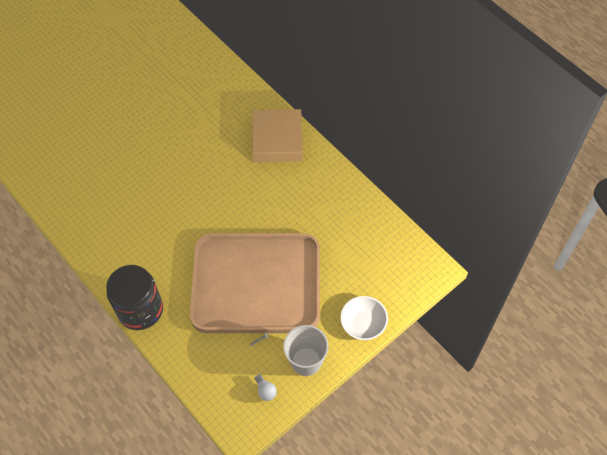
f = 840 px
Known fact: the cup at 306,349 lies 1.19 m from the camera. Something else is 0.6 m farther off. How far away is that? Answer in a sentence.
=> Going by the figure you gave, it's 1.79 m.
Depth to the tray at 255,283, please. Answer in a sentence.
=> The camera is 1.24 m from the tray at 255,283.
